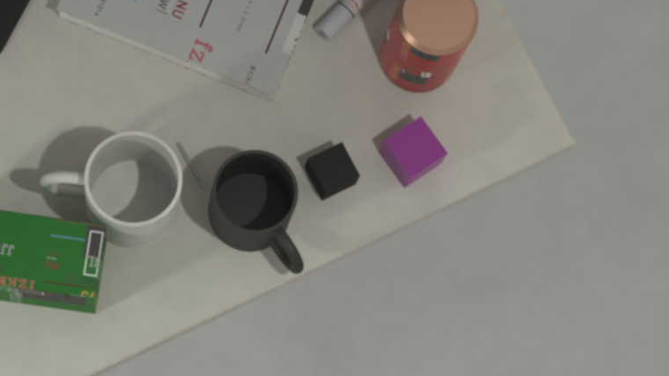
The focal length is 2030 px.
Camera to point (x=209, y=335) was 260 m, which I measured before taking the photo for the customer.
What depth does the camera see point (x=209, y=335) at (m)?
I think there's been a mix-up: it looks like 2.44 m, not 260 m.
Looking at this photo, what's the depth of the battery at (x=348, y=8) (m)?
Close to 1.73 m.
